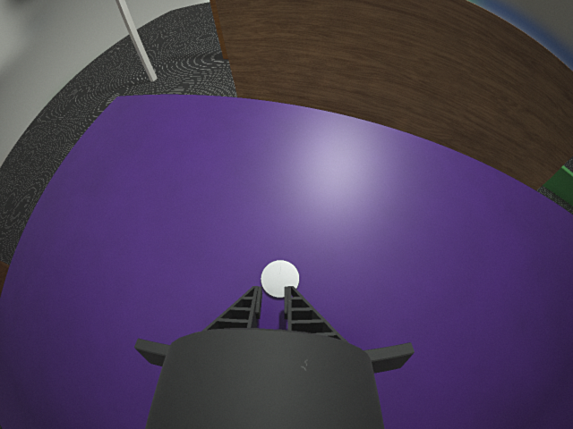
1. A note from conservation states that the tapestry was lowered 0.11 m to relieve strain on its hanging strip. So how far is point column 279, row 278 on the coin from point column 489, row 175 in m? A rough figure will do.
0.22 m
